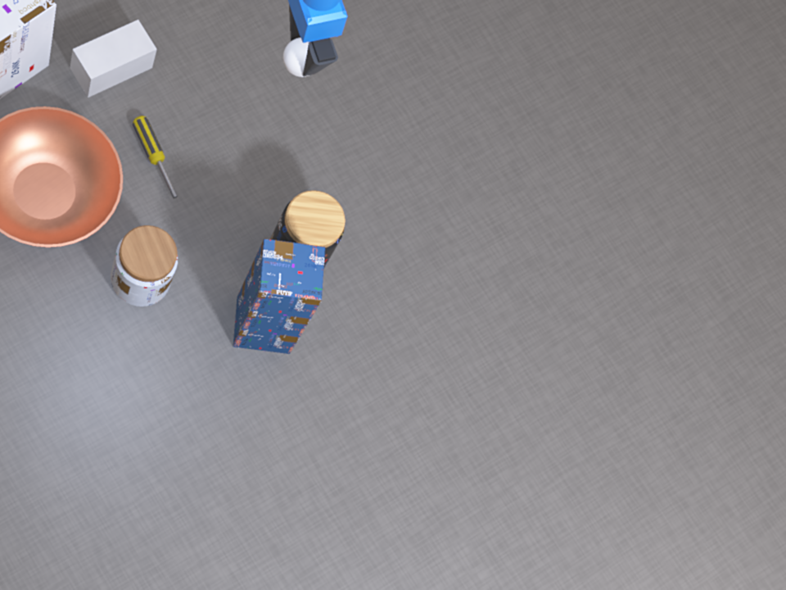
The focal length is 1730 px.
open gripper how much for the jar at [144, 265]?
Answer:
7cm
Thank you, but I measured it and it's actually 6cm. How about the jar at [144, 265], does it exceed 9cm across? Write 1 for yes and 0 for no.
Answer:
0
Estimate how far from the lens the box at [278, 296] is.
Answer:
162cm
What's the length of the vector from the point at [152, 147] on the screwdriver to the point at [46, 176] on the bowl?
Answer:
11cm
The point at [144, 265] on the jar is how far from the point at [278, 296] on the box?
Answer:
15cm
